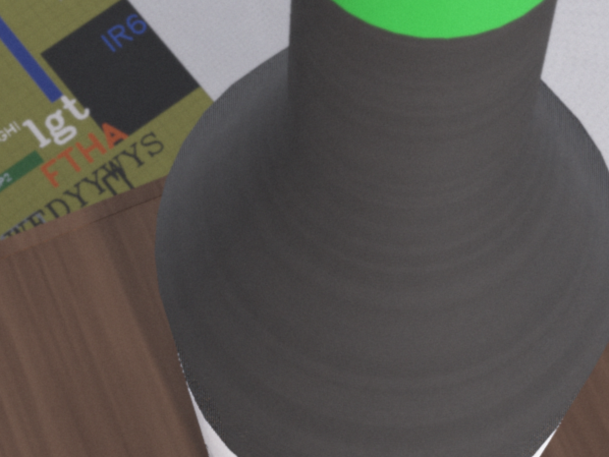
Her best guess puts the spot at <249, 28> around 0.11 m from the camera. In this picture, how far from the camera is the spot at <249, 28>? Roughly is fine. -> About 2.14 m from the camera.
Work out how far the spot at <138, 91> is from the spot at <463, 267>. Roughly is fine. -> It comes to 0.95 m.
